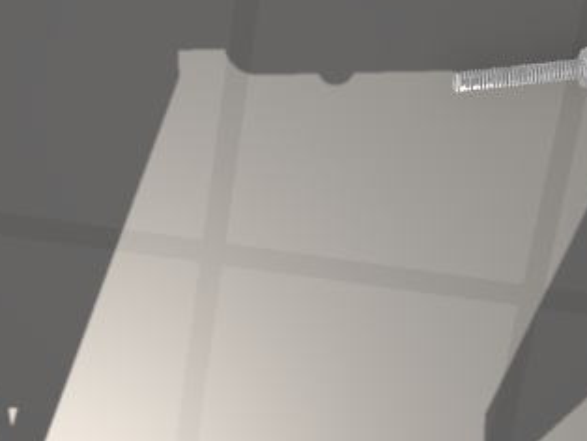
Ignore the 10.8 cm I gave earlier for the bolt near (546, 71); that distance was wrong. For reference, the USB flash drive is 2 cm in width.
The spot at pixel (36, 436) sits 12.6 cm from the camera.
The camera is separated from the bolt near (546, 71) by 12.1 cm.
